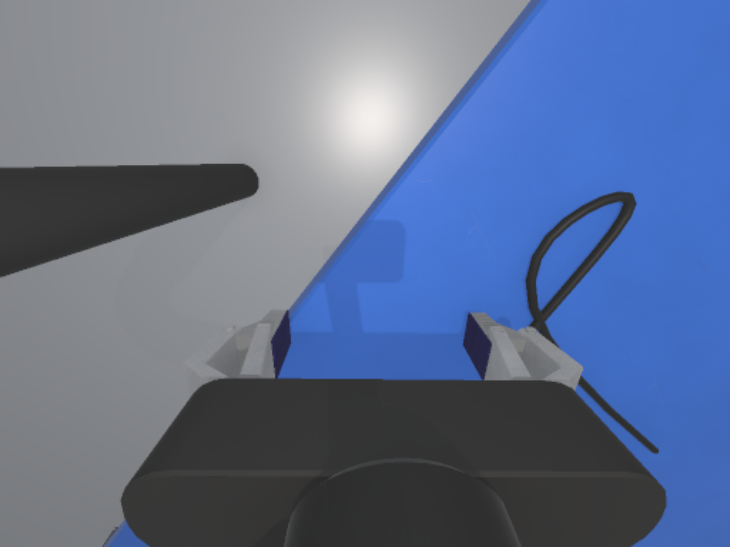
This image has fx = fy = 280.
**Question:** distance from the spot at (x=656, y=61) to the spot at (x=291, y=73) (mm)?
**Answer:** roughly 769mm

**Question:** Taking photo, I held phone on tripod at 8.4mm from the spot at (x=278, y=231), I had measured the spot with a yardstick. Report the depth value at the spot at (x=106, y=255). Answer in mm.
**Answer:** roughly 856mm

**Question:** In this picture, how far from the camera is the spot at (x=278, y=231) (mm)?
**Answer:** Roughly 839mm. The 8.4mm figure must have the wrong number or unit.

